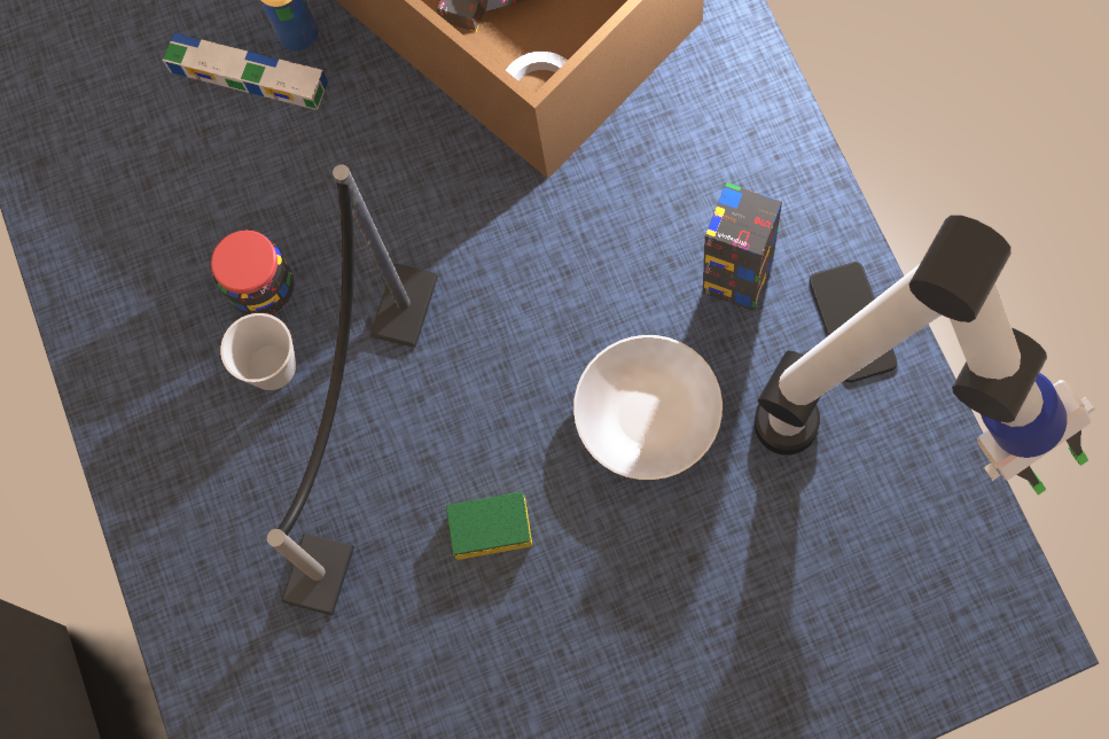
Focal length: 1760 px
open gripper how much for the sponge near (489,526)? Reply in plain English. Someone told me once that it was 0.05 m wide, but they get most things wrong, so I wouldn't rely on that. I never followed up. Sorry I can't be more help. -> 0.06 m, roughly.
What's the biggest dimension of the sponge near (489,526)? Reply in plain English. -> About 0.09 m.
